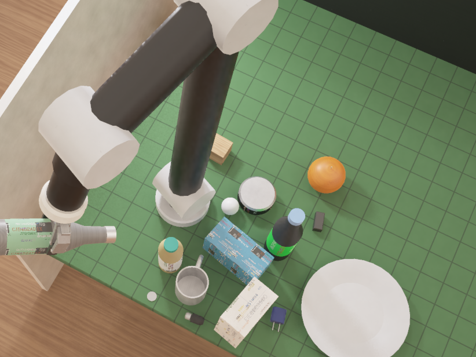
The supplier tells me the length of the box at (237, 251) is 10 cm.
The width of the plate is 17 cm.
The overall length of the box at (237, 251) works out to 10 cm.
